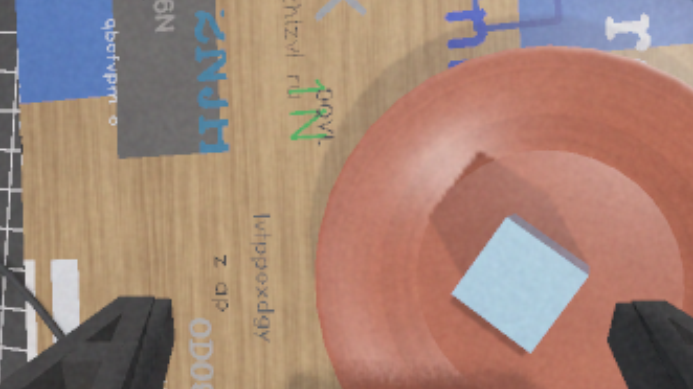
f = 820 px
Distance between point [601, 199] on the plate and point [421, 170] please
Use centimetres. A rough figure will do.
8 centimetres
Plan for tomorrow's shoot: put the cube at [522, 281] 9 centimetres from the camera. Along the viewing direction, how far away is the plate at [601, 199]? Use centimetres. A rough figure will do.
34 centimetres
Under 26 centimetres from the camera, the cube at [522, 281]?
no
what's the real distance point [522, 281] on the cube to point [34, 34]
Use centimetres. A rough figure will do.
28 centimetres
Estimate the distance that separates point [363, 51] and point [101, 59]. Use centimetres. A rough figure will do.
14 centimetres
